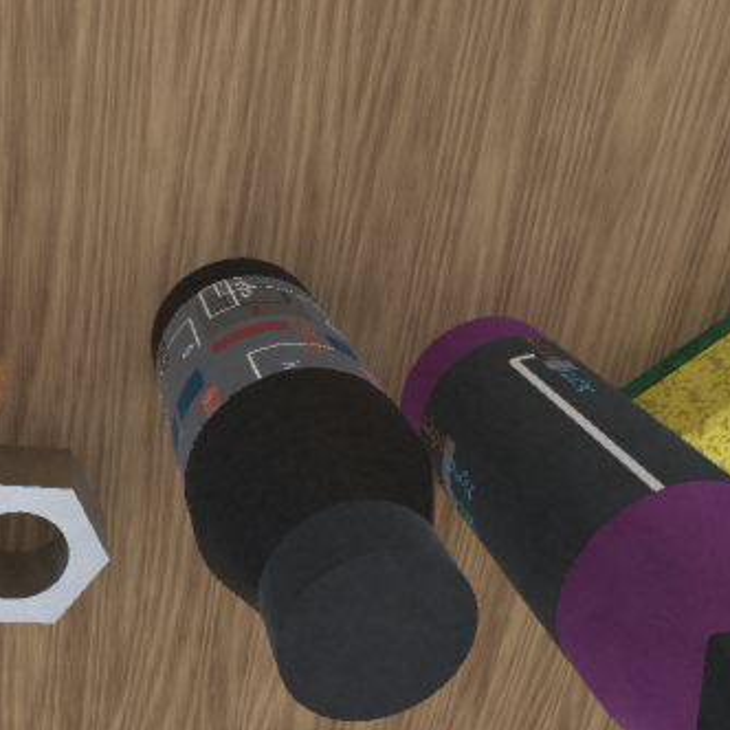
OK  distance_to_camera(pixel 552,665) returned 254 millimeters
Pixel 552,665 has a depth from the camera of 254 millimeters.
